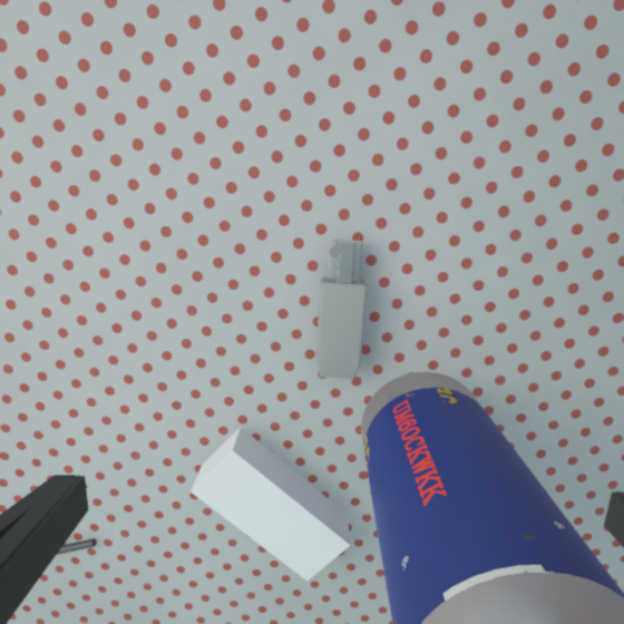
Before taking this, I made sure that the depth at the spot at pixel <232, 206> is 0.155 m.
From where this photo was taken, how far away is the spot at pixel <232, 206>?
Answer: 0.155 m.
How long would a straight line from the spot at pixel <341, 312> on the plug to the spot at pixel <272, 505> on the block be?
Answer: 0.081 m.
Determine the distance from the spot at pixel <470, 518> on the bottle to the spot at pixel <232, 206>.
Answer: 0.121 m.
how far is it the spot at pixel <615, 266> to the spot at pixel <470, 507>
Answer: 0.114 m.
